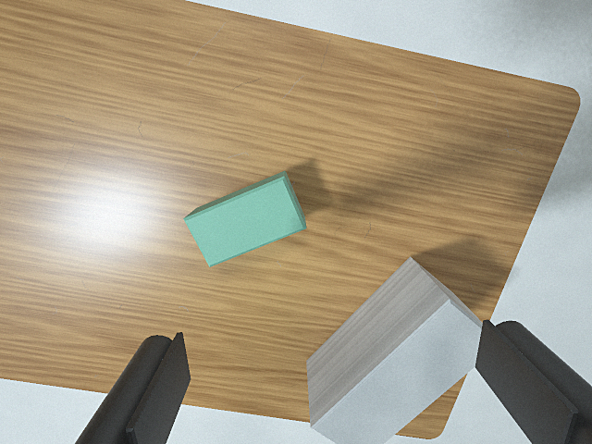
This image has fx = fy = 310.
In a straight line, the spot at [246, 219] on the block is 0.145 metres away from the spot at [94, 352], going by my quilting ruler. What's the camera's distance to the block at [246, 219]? 0.152 metres
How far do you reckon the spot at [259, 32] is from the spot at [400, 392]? 0.187 metres
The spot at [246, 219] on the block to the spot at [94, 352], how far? 0.145 metres
